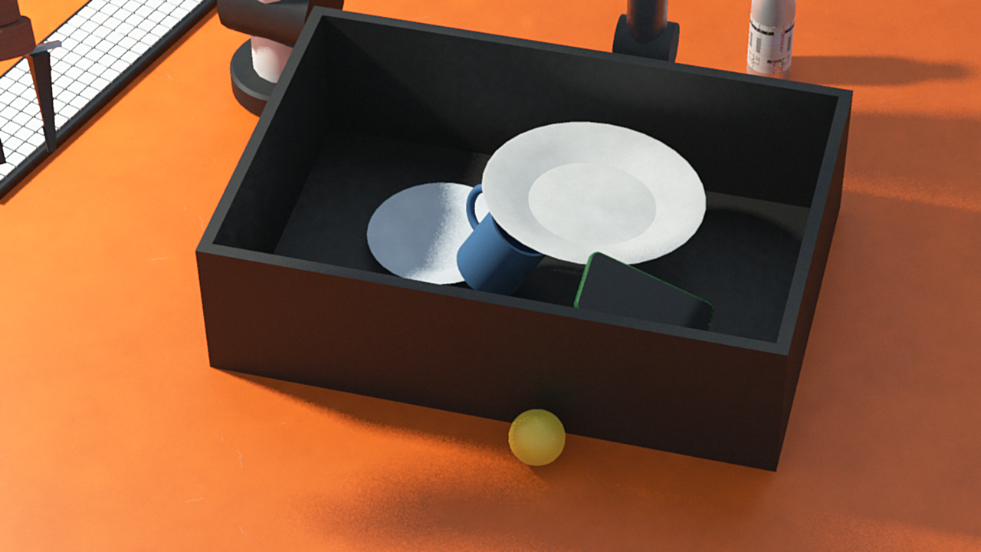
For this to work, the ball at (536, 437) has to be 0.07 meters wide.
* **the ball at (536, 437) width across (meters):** 0.05
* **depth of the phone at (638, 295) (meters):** 2.67
